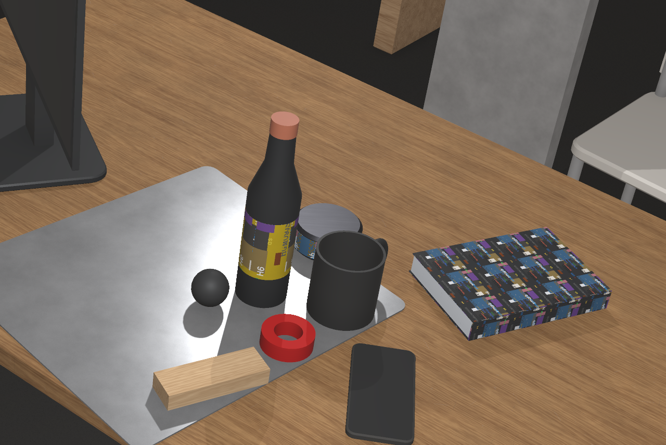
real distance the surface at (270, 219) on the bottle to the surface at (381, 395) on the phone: 0.7 ft
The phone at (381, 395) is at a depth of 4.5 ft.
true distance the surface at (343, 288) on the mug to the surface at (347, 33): 9.5 ft
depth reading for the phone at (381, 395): 4.5 ft
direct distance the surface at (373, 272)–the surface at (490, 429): 0.7 ft
